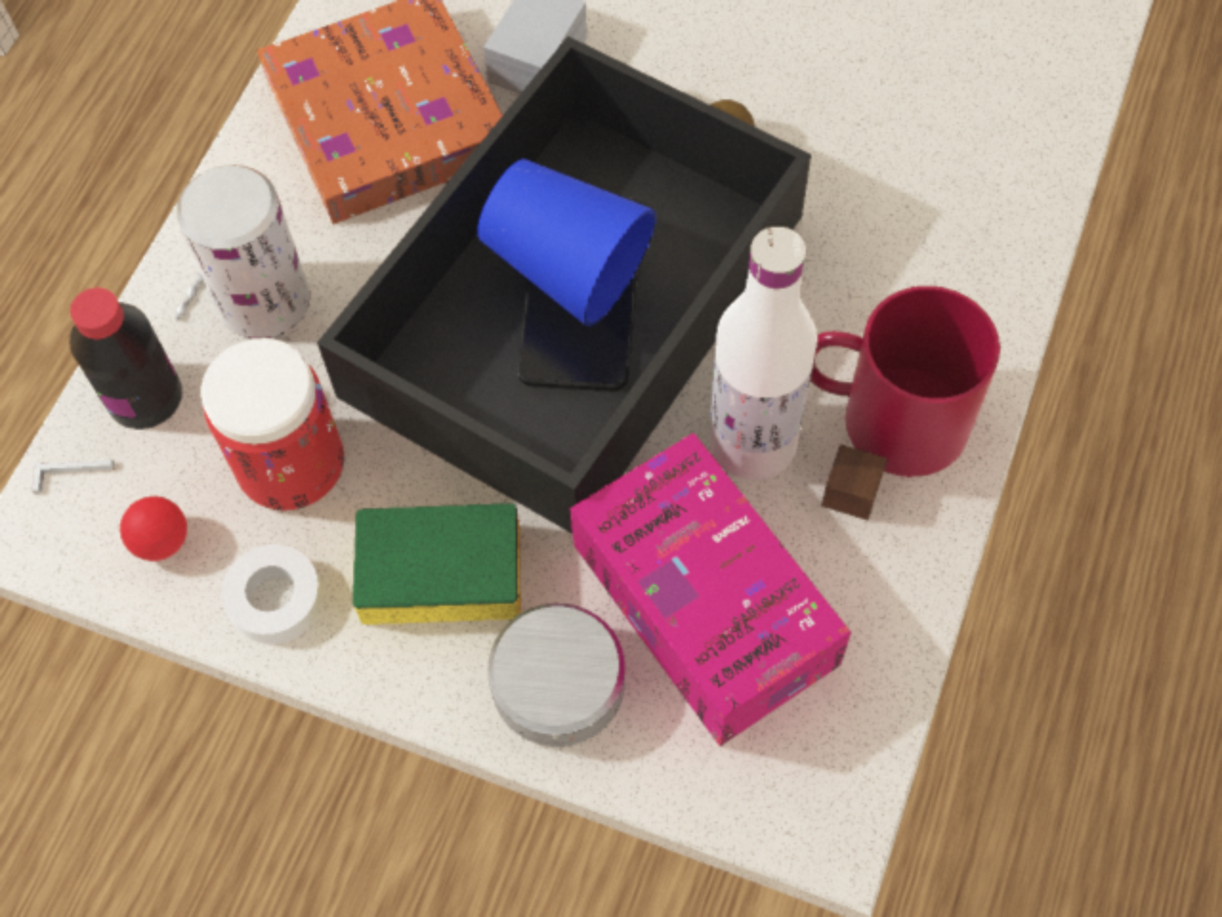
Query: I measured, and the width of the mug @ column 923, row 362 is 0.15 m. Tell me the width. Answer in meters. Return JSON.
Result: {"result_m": 0.15}
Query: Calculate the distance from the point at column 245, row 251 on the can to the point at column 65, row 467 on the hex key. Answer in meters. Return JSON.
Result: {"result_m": 0.249}
